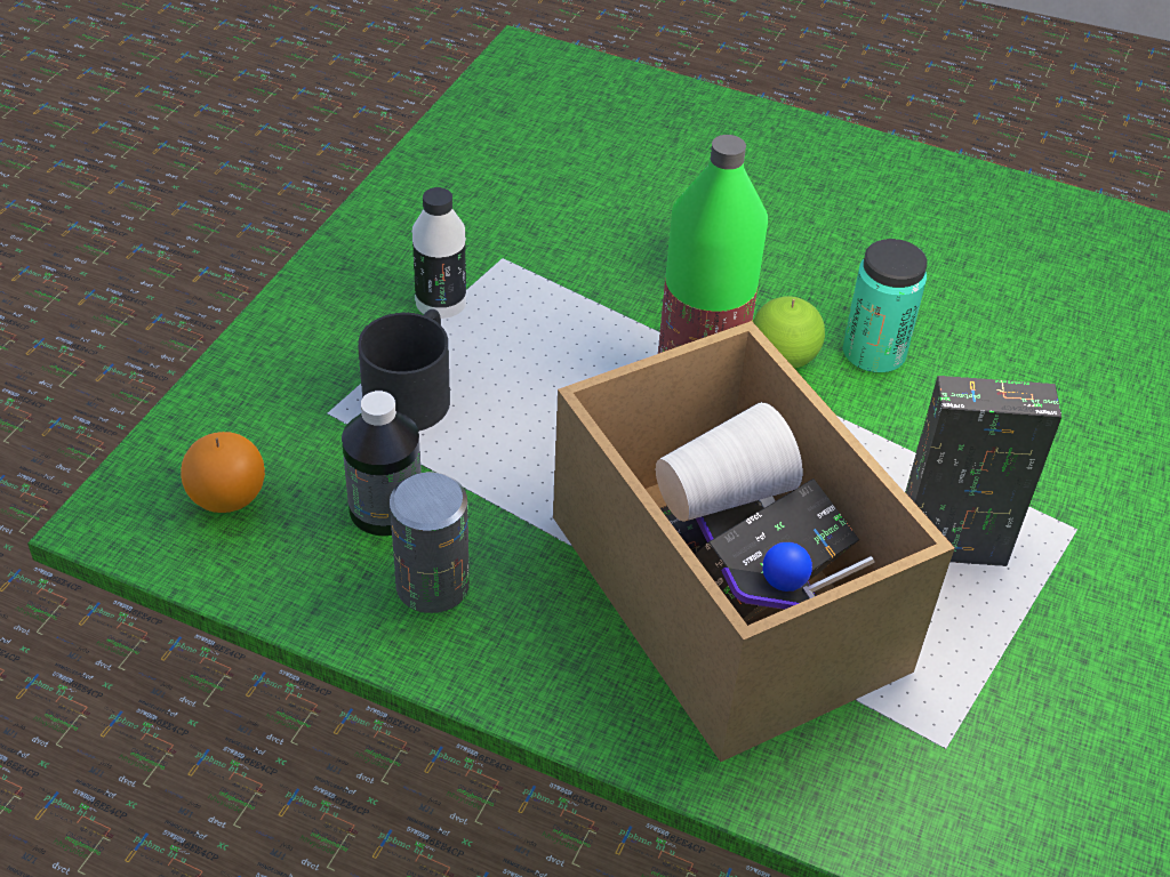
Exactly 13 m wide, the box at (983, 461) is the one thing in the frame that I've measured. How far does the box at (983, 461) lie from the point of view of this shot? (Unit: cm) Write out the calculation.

13 m can't be right, so I'll go by the picture.
True span ~ 10.9 cm
Endpoints: (916, 449), (1037, 482)
Span in pixels = sqrt((1037 - 916)**2 + (482 - 449)**2) = 125 px
Focal length ~ 1580 px
Depth = focal length * true span / span in pixels = 1580 * 10.9 / 125 = 137.8 cm
